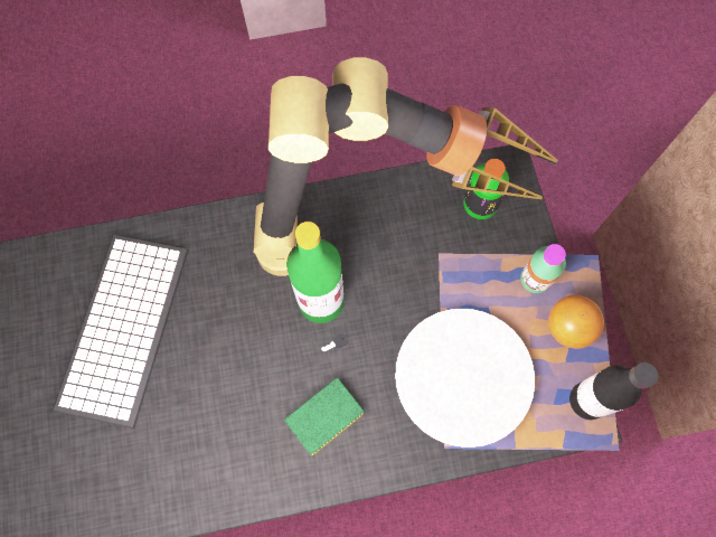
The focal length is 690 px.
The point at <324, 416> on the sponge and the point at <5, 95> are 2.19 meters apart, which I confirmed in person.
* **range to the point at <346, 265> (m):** 1.61
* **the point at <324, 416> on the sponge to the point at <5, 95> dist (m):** 2.19
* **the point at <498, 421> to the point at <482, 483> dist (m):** 0.95
